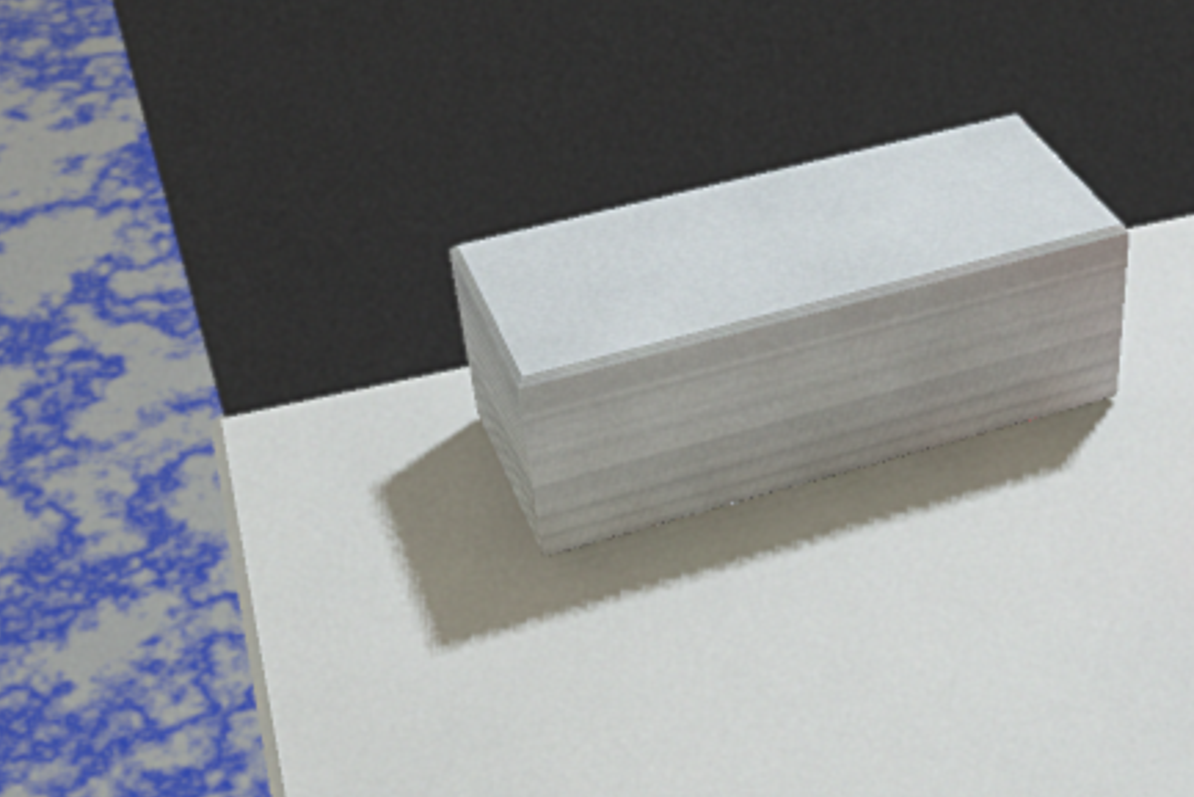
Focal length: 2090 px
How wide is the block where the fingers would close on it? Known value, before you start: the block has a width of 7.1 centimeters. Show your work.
Physical size = 7.1 cm (given)
So the width is 7.1 cm.
